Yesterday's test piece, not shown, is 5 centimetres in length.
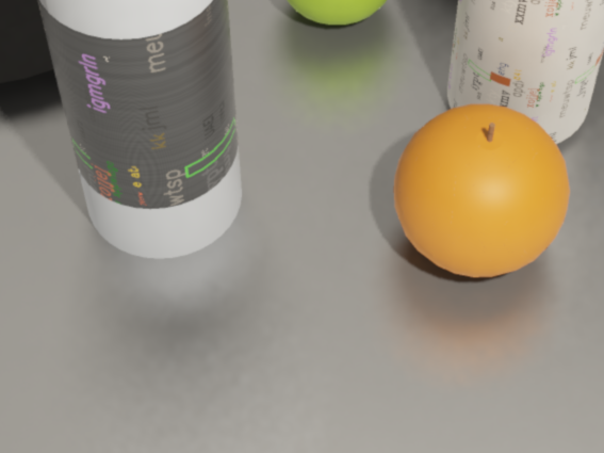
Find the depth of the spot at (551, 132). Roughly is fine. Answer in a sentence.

The distance between the lens and the spot at (551, 132) is 64 centimetres.

